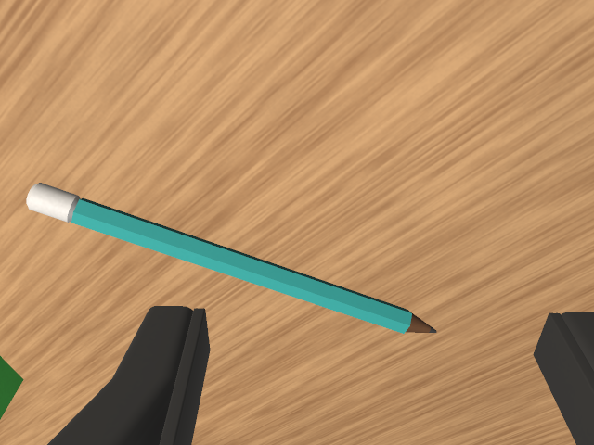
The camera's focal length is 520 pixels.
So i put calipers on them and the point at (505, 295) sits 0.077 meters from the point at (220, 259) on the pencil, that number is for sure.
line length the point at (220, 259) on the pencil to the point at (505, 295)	0.077 meters
